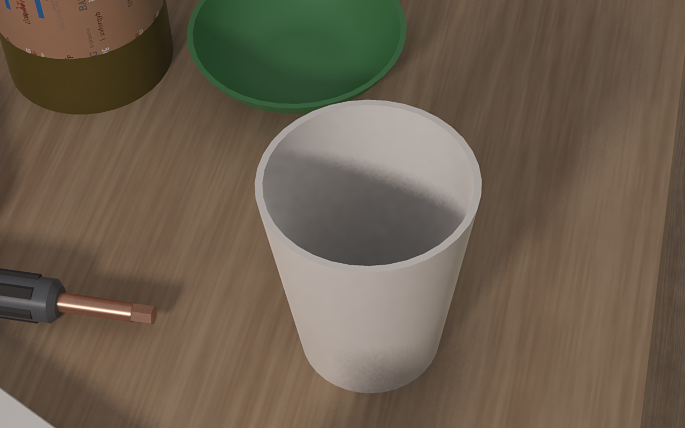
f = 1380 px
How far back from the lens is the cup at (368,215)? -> 61.3 centimetres.
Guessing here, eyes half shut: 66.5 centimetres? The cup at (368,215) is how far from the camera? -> 61.3 centimetres.
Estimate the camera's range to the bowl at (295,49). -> 73.8 centimetres.
